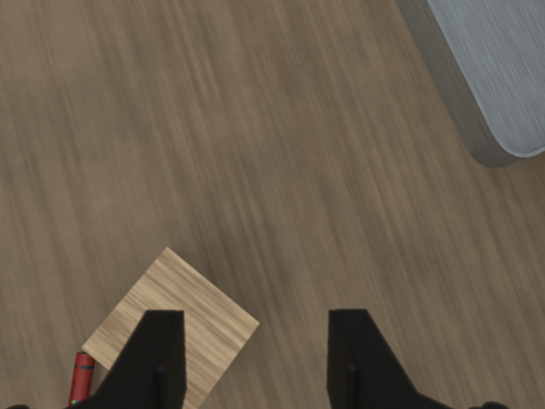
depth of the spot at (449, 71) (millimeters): 383
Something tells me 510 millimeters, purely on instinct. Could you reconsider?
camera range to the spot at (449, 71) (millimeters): 383
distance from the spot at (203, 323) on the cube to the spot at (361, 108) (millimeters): 203
